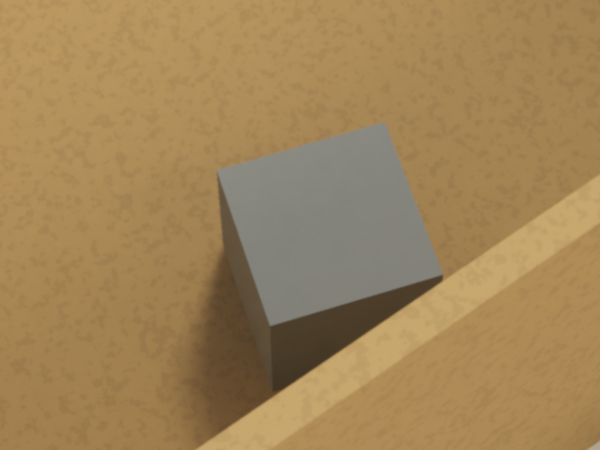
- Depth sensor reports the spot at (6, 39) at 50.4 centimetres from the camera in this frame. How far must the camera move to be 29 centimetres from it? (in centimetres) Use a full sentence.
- That comes to 21.4 centimetres.
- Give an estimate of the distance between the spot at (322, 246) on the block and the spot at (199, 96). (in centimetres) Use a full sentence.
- A string stretched from the spot at (322, 246) on the block to the spot at (199, 96) would measure 7.1 centimetres.
